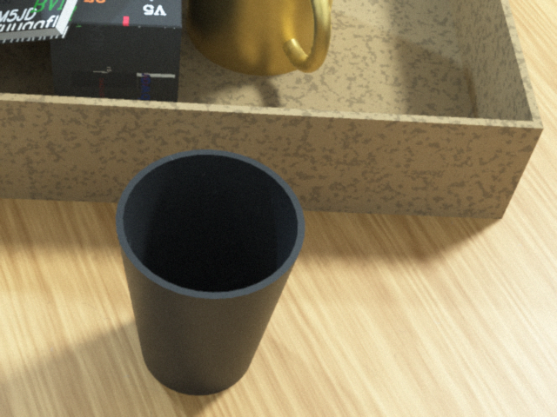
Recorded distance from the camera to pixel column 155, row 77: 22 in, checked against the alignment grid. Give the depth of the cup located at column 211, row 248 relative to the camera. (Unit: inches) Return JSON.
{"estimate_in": 19.5}
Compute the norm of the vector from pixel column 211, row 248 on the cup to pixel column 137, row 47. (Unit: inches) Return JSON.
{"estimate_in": 4.8}
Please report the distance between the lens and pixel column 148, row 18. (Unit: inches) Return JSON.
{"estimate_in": 21}
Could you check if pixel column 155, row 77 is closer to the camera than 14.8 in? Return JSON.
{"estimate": false}
